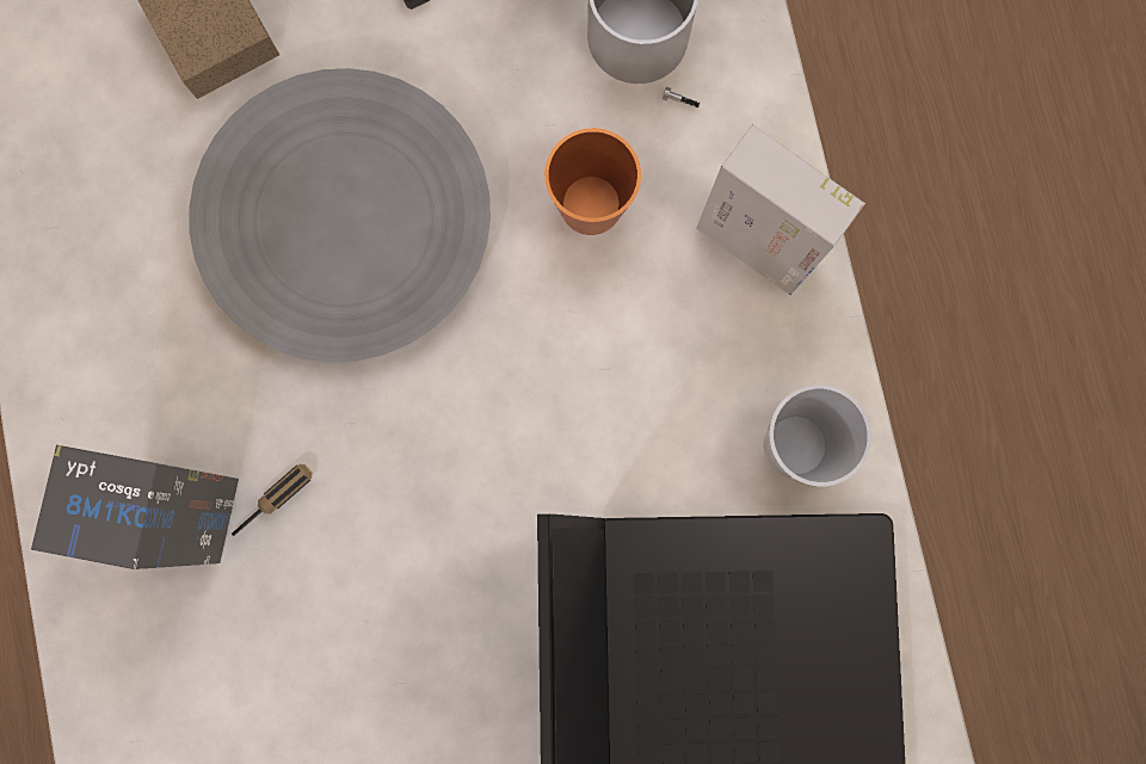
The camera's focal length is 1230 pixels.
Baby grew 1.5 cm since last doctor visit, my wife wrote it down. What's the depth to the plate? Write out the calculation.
Physical span ~ 24.6 cm
Opposite edges: (190, 224), (489, 206)
Apparent span = sqrt((489 - 190)**2 + (224 - 206)**2) = 300 px
Distance from the camera = focal length * physical span / apparent span = 1230 * 24.6 / 300 = 100.9 cm
